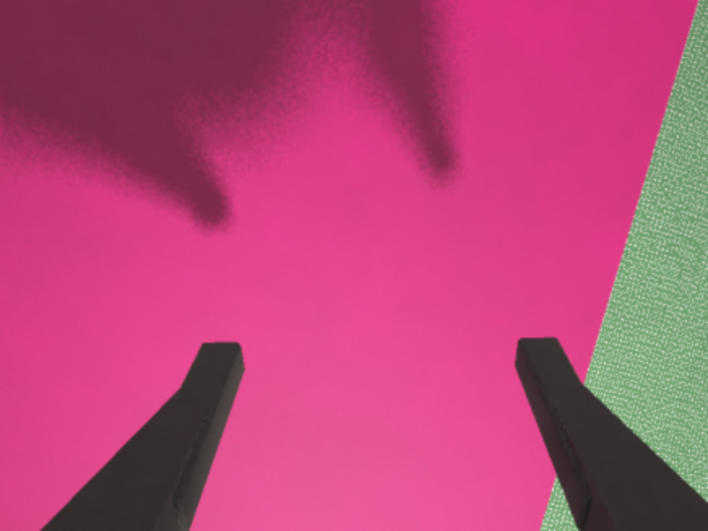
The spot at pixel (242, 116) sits 15 cm from the camera.
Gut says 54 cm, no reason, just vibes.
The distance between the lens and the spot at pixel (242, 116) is 15 cm.
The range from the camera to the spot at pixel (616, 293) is 107 cm.
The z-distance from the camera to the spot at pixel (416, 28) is 16 cm.
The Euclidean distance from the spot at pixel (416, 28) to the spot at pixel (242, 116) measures 6 cm.
